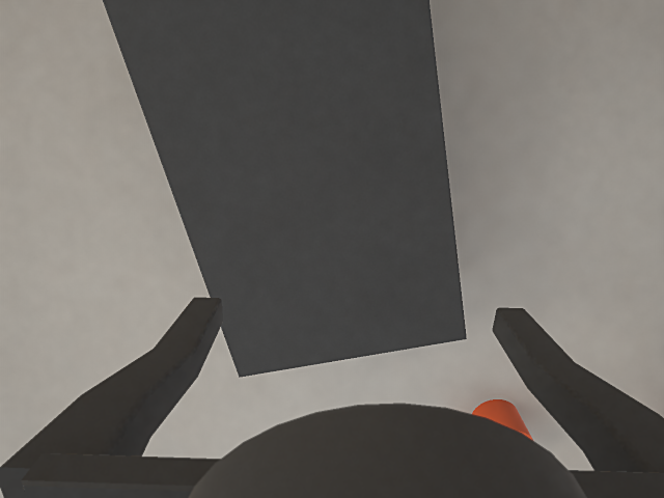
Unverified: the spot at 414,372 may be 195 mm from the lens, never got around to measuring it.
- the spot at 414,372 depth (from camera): 265 mm
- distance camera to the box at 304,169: 163 mm
